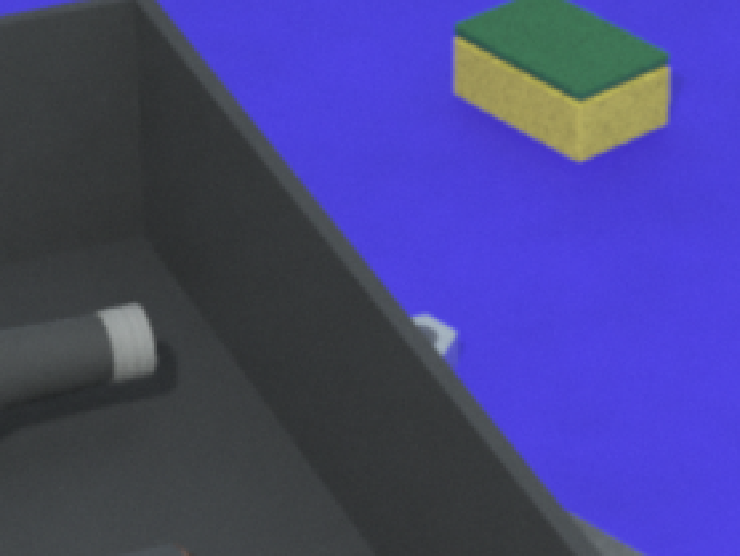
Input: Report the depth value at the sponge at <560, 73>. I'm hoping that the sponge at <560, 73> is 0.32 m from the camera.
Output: approx. 2.09 m
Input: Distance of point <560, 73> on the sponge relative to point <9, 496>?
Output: approx. 0.37 m
